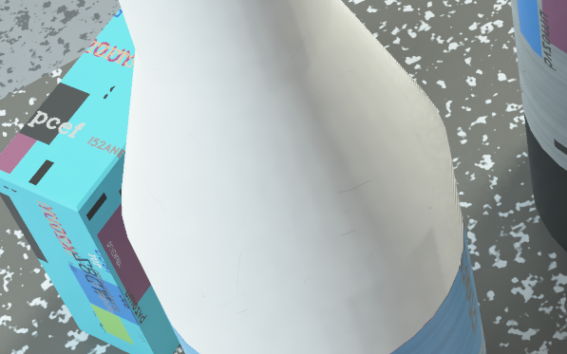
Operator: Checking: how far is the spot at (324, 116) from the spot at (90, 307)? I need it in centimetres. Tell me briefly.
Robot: approx 18.5 cm
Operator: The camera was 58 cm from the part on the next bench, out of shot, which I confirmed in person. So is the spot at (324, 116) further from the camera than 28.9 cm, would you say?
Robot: No.
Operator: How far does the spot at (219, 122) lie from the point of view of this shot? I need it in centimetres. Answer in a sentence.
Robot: It's 22.9 cm away.
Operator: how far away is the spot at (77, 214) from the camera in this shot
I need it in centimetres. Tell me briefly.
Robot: Depth: 35.2 cm.
